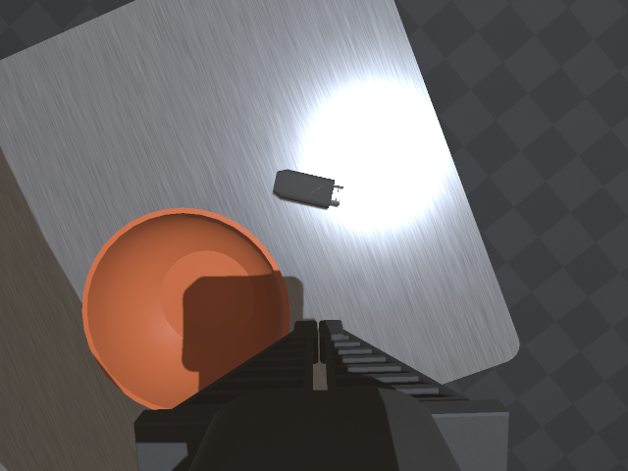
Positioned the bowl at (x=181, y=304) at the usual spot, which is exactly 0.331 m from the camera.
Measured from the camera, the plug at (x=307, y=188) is 0.313 m away.
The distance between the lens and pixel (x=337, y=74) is 0.318 m.
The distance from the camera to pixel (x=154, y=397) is 0.289 m.
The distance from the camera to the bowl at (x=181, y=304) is 0.331 m.
